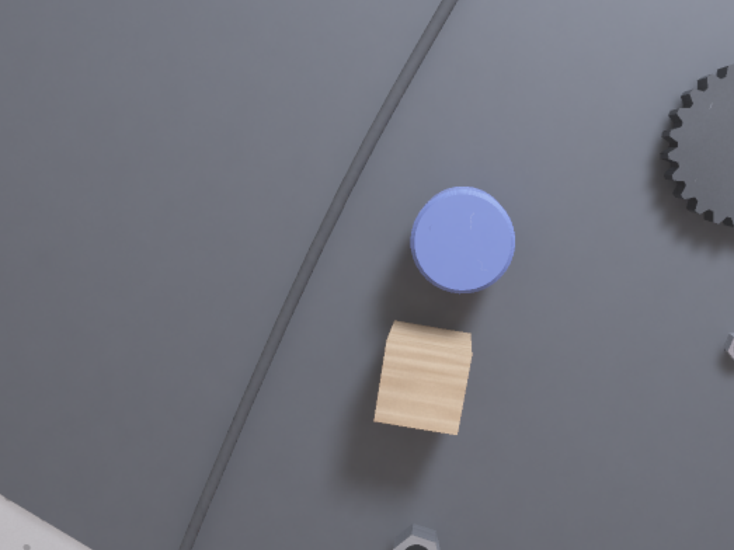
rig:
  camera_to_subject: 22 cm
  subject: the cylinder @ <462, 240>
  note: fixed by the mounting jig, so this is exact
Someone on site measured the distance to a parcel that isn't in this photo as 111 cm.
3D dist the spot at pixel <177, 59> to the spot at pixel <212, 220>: 6 cm.
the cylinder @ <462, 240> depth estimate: 22 cm.
